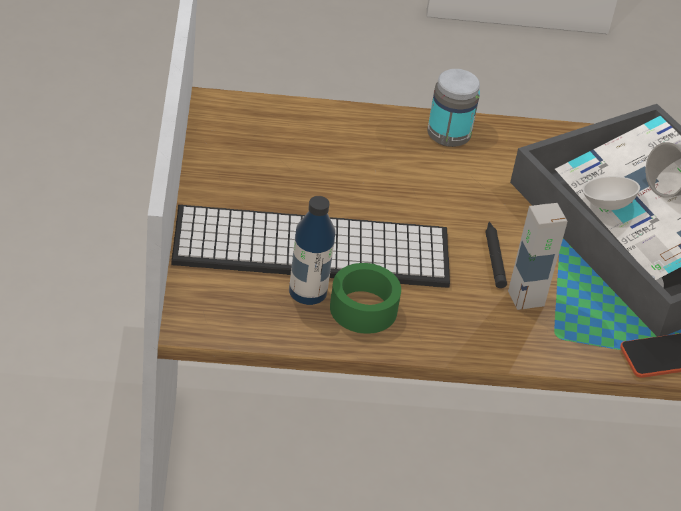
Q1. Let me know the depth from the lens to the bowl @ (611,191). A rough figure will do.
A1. 2.6 metres

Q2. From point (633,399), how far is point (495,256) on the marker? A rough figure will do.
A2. 1.1 metres

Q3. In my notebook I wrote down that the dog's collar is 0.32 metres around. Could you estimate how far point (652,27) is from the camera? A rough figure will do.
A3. 4.6 metres

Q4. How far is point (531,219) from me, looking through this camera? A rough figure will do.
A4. 2.4 metres

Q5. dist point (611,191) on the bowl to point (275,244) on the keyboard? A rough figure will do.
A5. 0.6 metres

